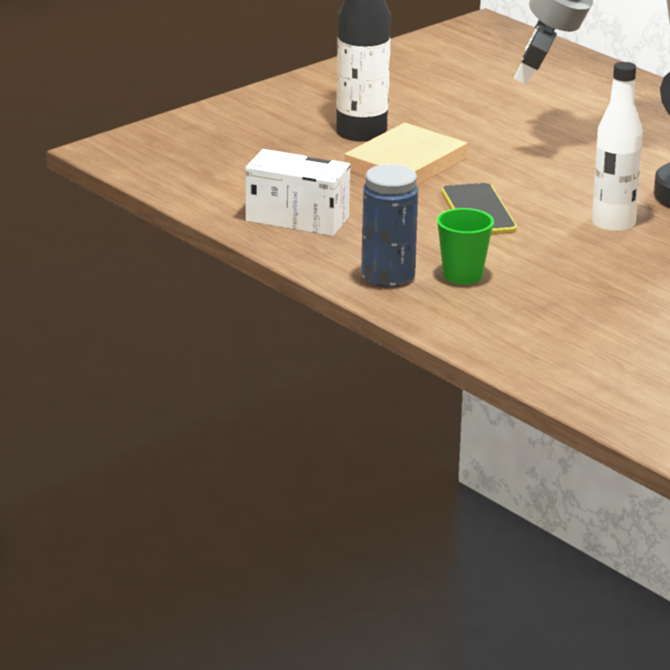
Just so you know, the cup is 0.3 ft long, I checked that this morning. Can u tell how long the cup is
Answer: 0.3 ft
